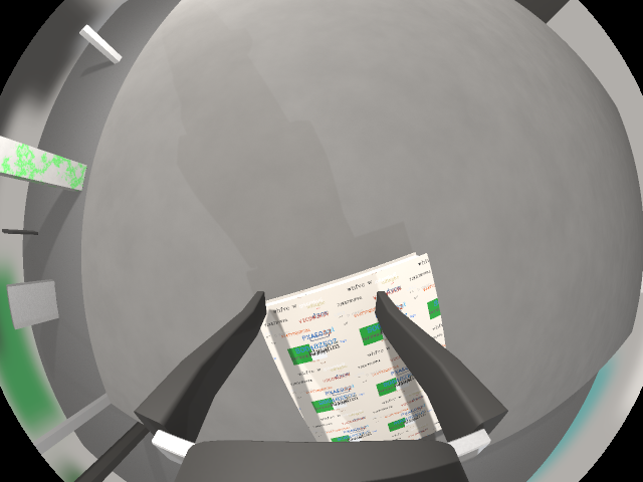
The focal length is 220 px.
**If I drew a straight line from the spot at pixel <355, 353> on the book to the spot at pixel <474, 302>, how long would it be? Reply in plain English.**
Straight-line distance, the spot at pixel <355, 353> on the book to the spot at pixel <474, 302>: 4.7 in.

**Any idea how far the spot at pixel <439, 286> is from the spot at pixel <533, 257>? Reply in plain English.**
The 3D distance between the spot at pixel <439, 286> and the spot at pixel <533, 257> comes to 5.3 in.

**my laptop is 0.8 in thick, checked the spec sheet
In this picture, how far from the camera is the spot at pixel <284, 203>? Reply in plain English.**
The z-distance from the camera to the spot at pixel <284, 203> is 6.3 in.

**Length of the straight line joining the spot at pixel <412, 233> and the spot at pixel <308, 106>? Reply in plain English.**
As the crow flies, the spot at pixel <412, 233> to the spot at pixel <308, 106> is 5.3 in.

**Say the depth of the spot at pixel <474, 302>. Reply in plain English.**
Along the camera's viewing axis, the spot at pixel <474, 302> is 6.2 in out.

